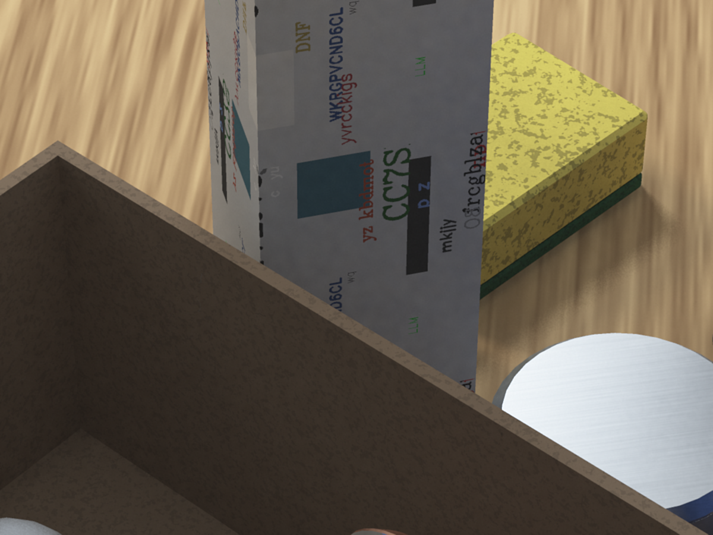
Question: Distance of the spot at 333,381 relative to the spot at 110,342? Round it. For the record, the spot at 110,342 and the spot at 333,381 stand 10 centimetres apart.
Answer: 10 centimetres

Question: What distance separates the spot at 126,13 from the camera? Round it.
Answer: 111 centimetres

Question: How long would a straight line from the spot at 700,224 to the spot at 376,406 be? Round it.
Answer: 24 centimetres

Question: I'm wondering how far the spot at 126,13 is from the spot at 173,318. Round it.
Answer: 26 centimetres

